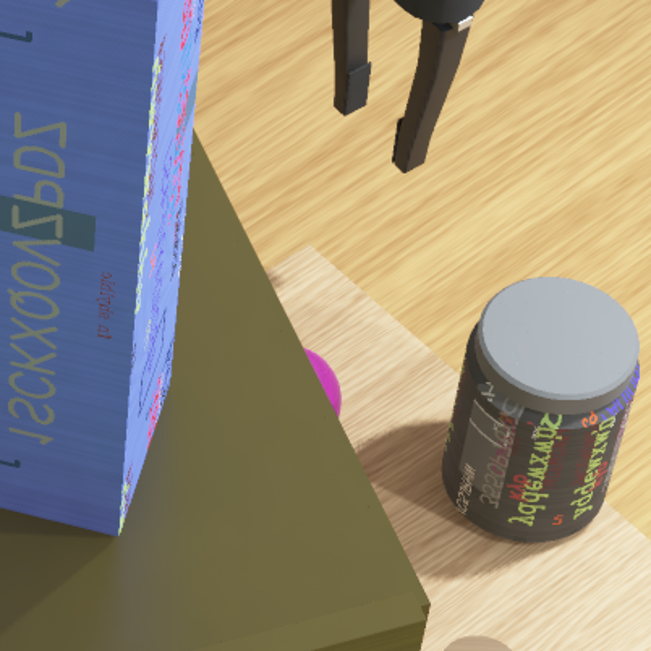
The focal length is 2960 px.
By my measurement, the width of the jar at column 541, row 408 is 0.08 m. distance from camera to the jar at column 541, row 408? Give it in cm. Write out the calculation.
True size ≈ 8.0 cm (as stated)
Opposite edges: (458, 385), (622, 432)
Size in pixels = √((622 - 458)² + (432 - 385)²) = 171 px
Distance from the camera = focal length · true size / size in pixels = 2960 · 8.0 / 171 = 138.5 cm
